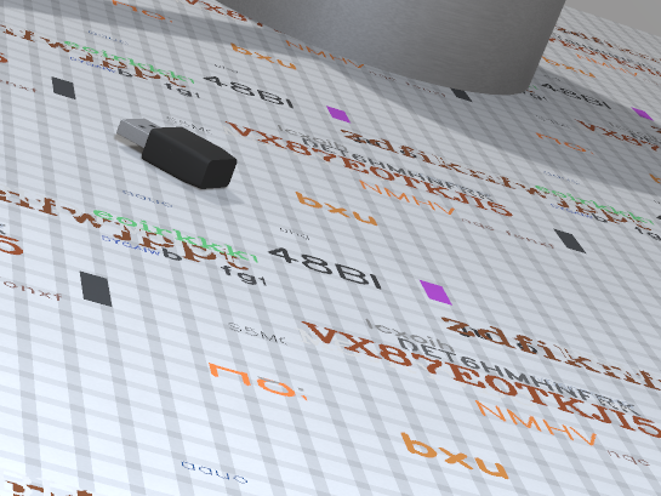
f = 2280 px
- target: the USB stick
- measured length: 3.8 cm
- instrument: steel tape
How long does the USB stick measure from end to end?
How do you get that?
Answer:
Actual span = 3.8 cm (from the question)
So the length is 3.8 cm.
